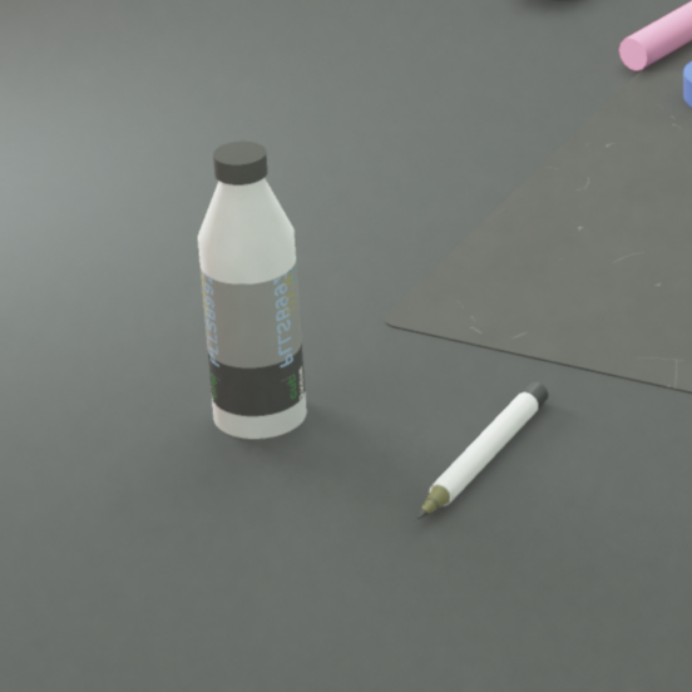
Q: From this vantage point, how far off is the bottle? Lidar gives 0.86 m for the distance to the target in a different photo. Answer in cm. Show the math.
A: Actual size ≈ 17.9 cm
Edge pixels: (239, 141), (261, 438)
Apparent size = √((261 − 239)² + (438 − 141)²) = 298 px
Focal length ≈ 2980 px
Depth = focal length × actual size / apparent size = 2980 × 17.9 / 298 = 179.0 cm
